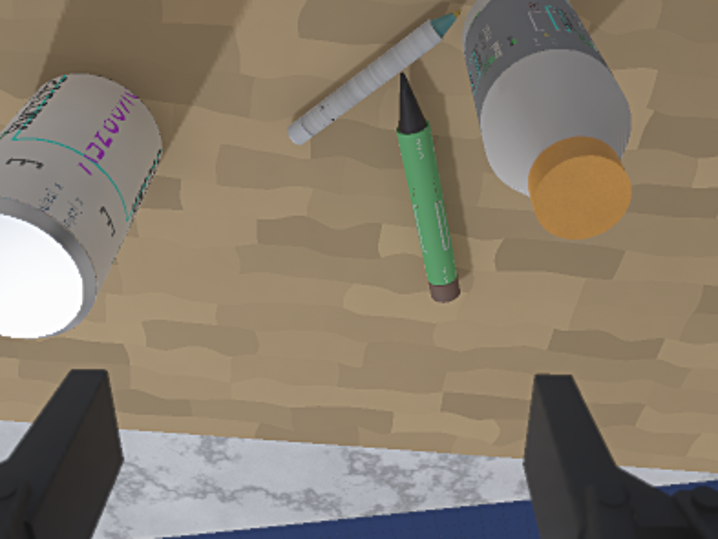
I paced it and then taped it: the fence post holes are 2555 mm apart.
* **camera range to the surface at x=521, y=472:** 542 mm.
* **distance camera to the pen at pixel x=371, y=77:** 370 mm.
